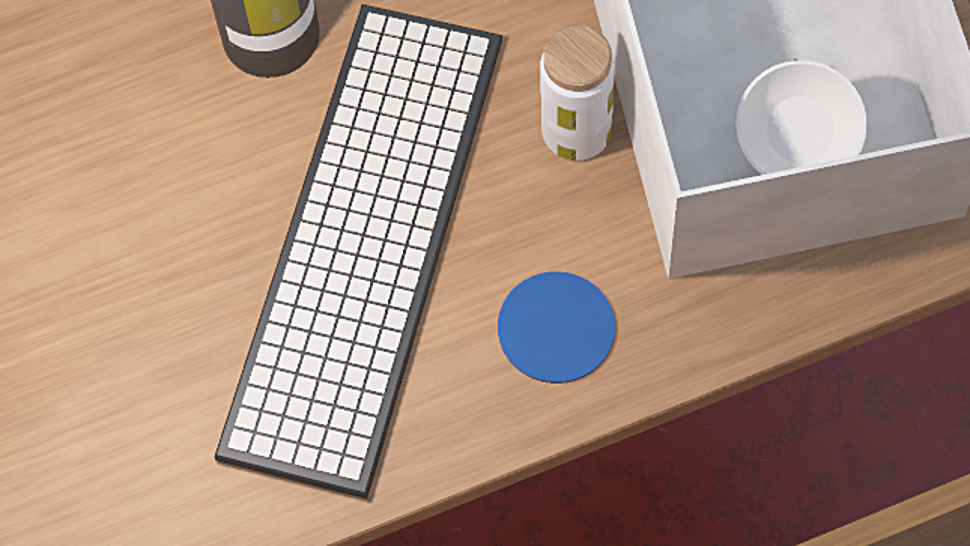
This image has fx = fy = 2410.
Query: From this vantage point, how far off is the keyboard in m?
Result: 2.04 metres.
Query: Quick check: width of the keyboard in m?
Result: 0.13 metres.
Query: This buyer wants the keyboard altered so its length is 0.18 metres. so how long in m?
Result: 0.43 metres.
